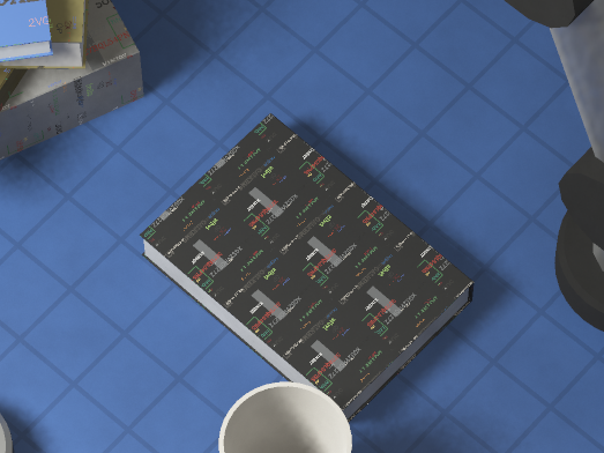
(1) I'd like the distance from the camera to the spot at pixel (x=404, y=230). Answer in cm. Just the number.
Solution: 220
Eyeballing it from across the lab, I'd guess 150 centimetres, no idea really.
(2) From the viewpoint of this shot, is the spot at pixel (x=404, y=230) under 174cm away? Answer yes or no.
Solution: No.
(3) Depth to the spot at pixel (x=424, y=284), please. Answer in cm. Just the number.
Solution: 218
